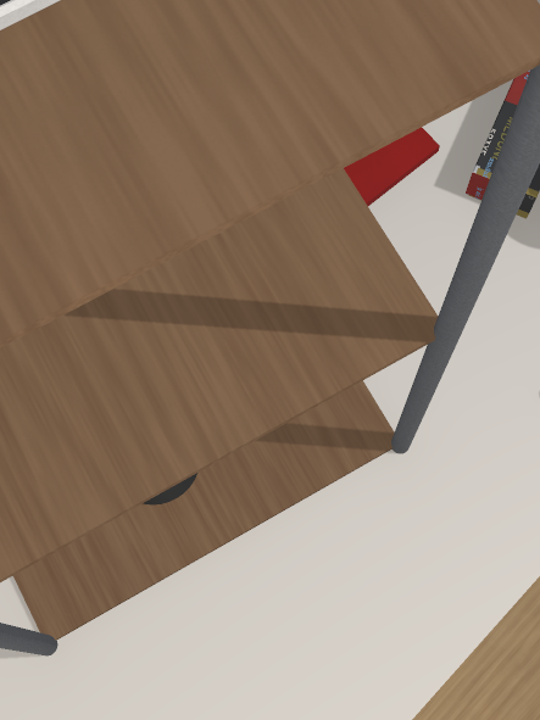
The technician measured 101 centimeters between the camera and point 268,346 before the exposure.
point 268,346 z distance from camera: 101 centimeters.
